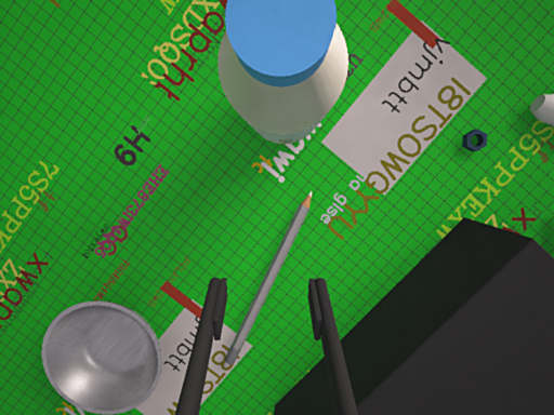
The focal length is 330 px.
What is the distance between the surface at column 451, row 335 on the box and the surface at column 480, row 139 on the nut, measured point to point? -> My estimate is 0.131 m.
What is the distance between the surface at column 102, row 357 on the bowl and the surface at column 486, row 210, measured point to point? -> It's about 0.304 m.
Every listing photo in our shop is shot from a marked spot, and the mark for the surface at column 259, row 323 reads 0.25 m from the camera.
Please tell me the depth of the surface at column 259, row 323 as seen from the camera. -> The stated value is 0.25 m.
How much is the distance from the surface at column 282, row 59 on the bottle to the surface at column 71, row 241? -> It comes to 0.228 m.
